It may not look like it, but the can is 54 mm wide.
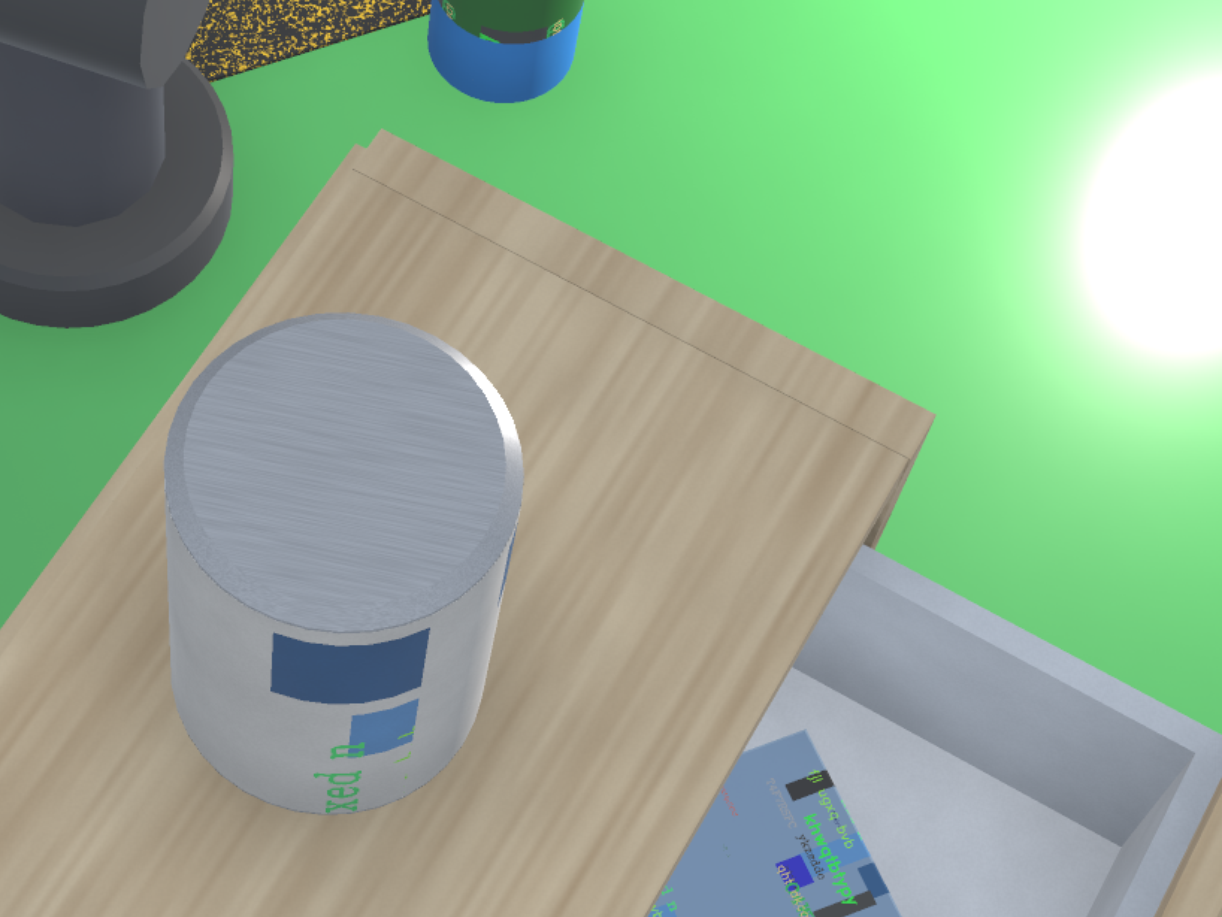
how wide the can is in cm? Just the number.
5.4
